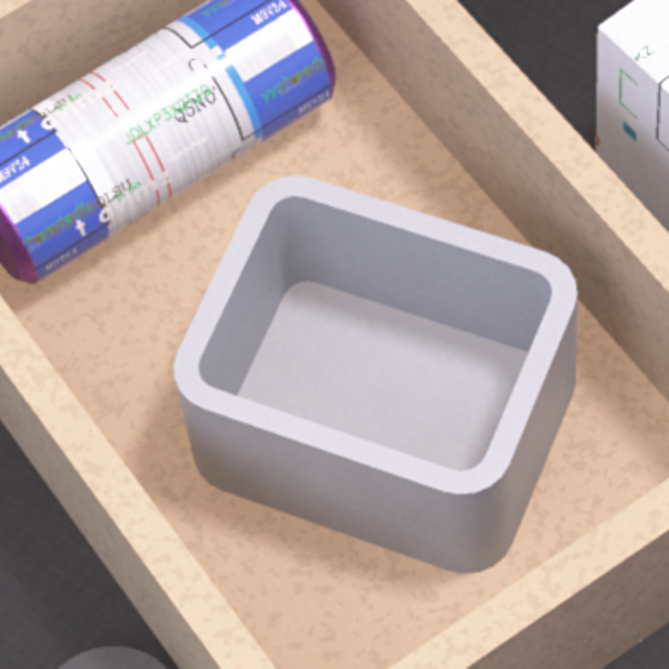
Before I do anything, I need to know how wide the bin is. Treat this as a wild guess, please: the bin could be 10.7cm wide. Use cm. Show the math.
Depth ≈ 98.6 cm
Endpoints: (199, 306), (556, 432)
Apparent size = √((556 − 199)² + (432 − 306)²) = 379 px
Focal length ≈ 3010 px
Physical size = depth × apparent size / focal length = 98.6 × 379 / 3010 = 12.4 cm
